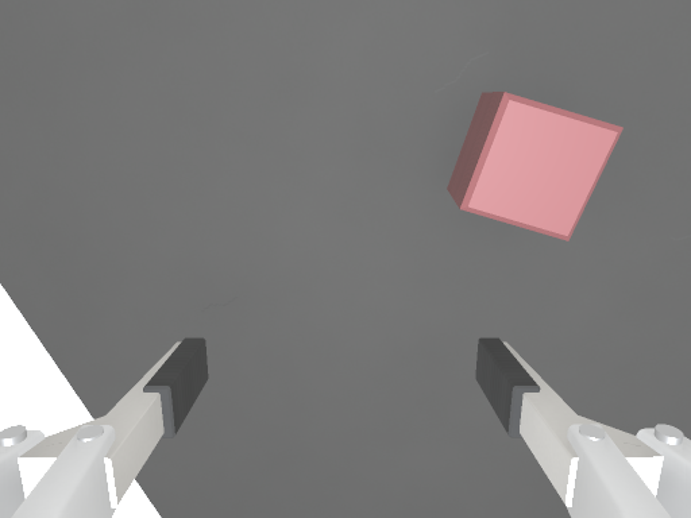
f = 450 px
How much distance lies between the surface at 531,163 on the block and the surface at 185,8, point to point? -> 0.106 metres
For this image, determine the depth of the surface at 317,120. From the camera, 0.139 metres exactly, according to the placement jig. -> 0.139 metres
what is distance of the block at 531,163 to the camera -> 0.11 metres
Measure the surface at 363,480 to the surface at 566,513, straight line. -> 0.083 metres
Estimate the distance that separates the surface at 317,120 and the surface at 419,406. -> 0.11 metres
